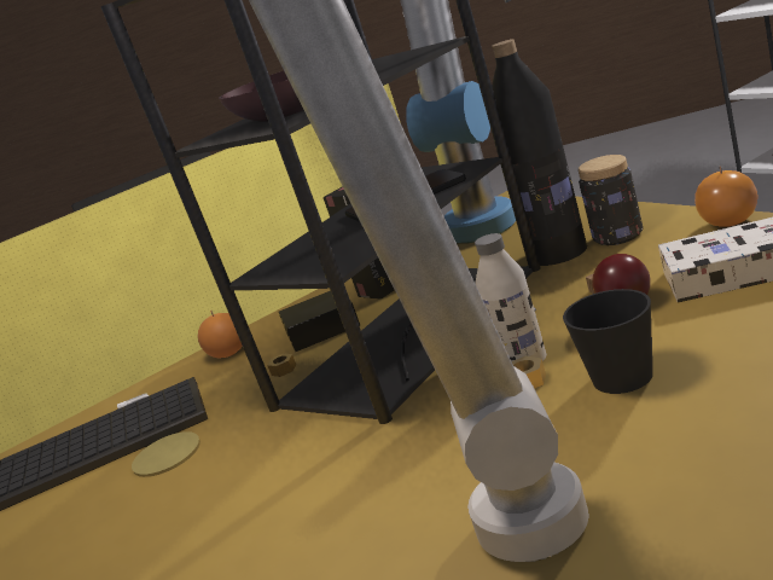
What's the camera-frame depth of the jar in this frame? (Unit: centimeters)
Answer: About 116.9 cm.
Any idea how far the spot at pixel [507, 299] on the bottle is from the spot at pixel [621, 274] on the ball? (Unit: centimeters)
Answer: About 15 cm.
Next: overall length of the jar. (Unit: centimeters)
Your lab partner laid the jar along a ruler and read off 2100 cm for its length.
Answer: About 12.2 cm, going by the photo. Is 2100 cm a typo?
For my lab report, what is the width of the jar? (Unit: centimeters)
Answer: About 7 cm.
